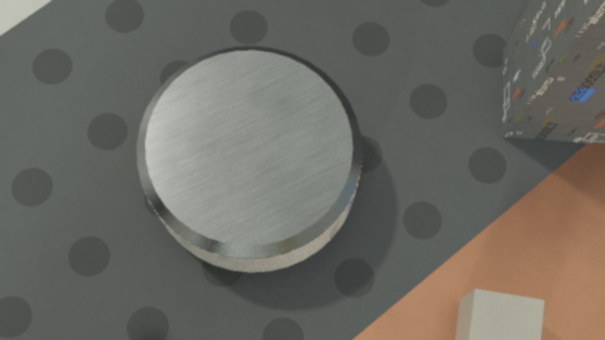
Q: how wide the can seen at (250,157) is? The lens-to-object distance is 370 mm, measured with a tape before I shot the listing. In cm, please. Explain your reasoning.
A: Depth ≈ 37.0 cm (given)
Opposite edges: (140, 127), (356, 188)
Size in the image = sqrt((356 - 140)^2 + (188 - 127)^2) = 224 px
Focal length ≈ 750 px
Physical size = depth * size in the image / focal length = 37.0 * 224 / 750 = 11.1 cm
